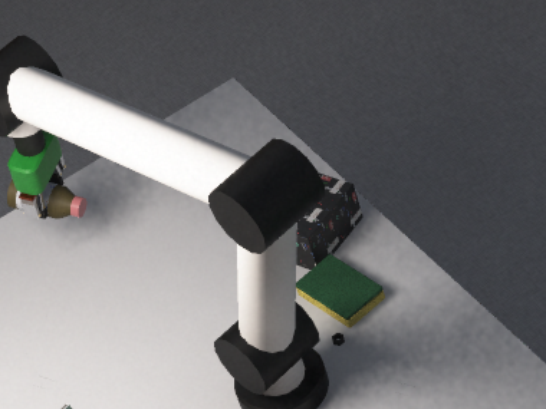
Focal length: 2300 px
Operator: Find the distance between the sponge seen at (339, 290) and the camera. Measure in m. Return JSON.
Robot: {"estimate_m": 3.29}
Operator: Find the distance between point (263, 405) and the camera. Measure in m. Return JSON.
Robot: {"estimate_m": 3.16}
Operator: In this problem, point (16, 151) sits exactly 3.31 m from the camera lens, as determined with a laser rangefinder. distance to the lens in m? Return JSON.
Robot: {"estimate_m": 3.31}
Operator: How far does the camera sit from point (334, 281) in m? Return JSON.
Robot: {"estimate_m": 3.31}
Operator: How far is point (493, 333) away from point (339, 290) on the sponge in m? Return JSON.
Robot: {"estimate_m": 0.24}
